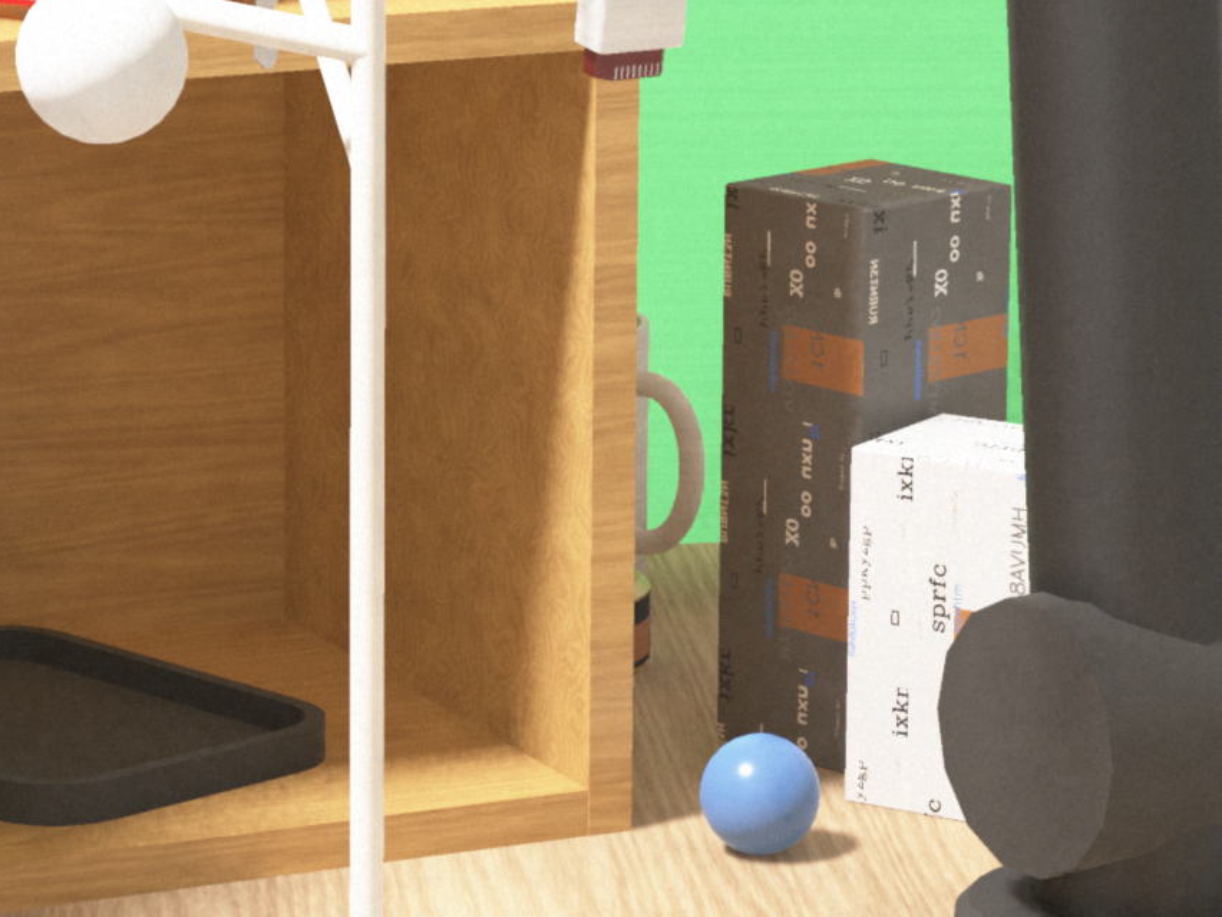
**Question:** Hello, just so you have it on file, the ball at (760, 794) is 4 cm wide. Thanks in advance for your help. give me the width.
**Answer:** 4 cm

